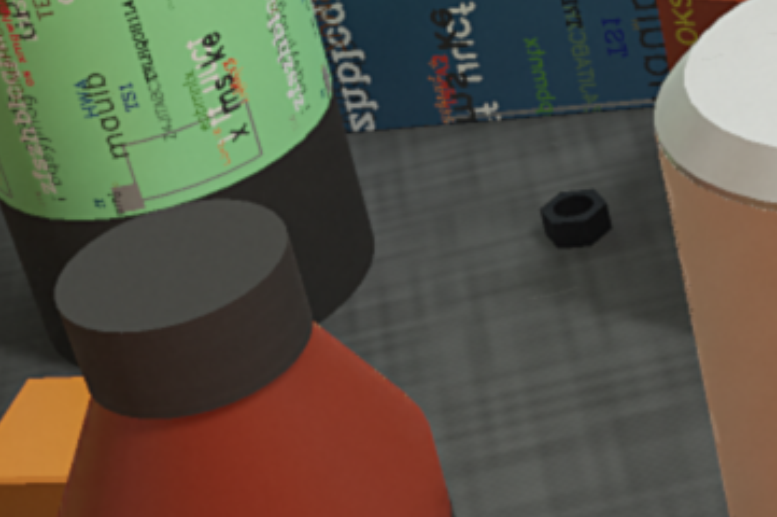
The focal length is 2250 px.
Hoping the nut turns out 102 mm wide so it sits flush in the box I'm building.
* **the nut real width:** 14 mm
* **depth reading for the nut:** 479 mm
